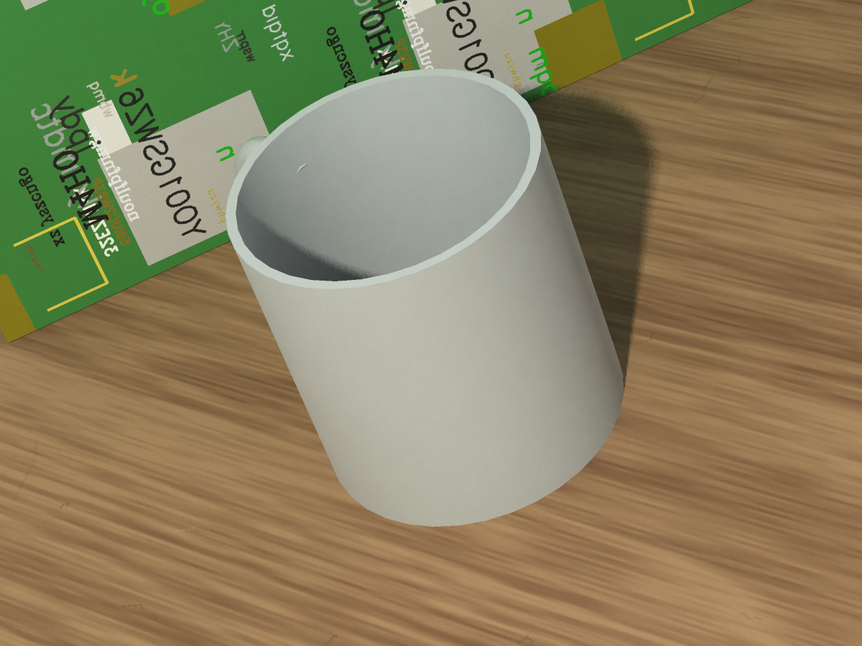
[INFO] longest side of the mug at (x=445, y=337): 0.131 meters
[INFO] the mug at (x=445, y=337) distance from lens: 0.739 meters
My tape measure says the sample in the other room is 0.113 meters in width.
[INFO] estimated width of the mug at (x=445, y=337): 0.089 meters
